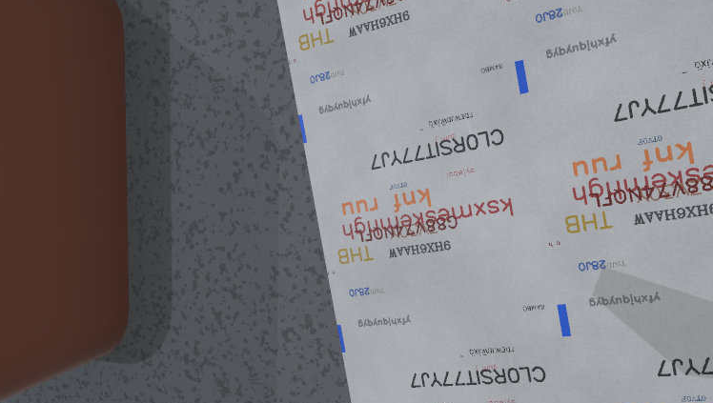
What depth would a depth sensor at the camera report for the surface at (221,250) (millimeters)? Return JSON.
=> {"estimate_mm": 224}
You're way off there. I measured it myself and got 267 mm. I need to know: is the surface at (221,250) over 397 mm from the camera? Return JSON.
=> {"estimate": false}
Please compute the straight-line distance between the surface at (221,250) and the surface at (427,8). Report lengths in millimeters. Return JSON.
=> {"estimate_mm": 155}
